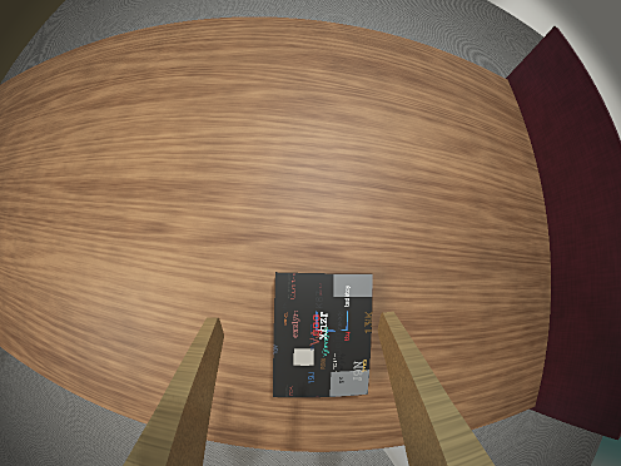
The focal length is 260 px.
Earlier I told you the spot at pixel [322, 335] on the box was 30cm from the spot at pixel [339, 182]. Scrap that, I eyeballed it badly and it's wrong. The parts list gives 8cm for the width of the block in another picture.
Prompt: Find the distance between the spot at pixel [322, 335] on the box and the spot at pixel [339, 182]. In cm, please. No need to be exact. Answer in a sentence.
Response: A straight line from the spot at pixel [322, 335] on the box to the spot at pixel [339, 182] would be 22cm long.

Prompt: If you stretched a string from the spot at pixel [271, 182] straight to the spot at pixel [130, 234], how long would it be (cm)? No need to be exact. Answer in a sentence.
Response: As the crow flies, the spot at pixel [271, 182] to the spot at pixel [130, 234] is 24cm.

